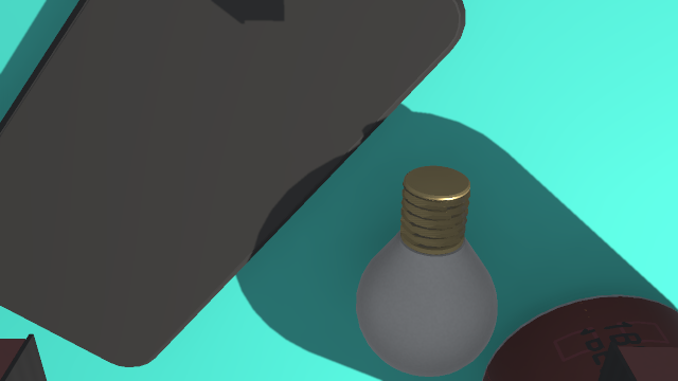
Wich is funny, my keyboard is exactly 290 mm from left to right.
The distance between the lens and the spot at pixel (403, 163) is 171 mm.
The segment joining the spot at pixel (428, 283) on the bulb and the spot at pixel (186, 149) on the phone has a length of 70 mm.
